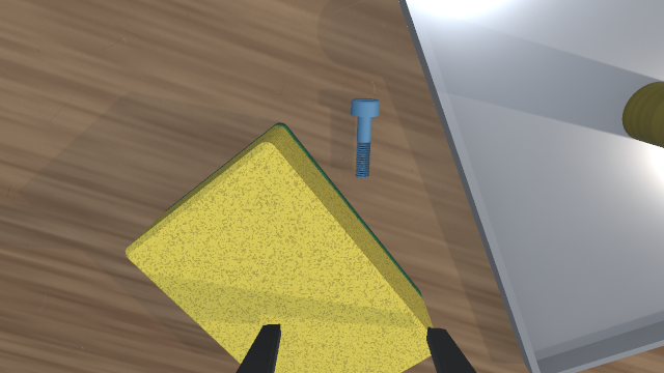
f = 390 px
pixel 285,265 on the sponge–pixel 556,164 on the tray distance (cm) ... 12.1
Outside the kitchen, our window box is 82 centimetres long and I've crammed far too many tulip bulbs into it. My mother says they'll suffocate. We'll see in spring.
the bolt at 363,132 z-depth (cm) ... 15.4
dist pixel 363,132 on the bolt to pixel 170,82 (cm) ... 8.1
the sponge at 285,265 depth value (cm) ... 14
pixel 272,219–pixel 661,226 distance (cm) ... 17.3
